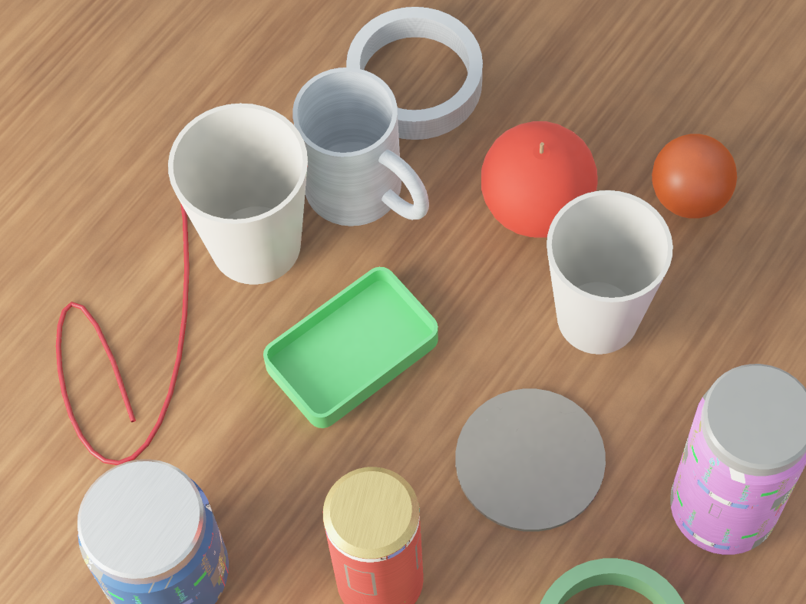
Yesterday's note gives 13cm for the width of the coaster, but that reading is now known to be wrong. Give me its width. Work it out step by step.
Distance from the camera ≈ 112.6 cm
Edges: (455, 460), (605, 460)
Apparent size = 605 − 455 = 150 px
Focal length ≈ 1780 px
Real size = distance from the camera × apparent size ÷ focal length = 112.6 × 150 ÷ 1780 = 9.5 cm
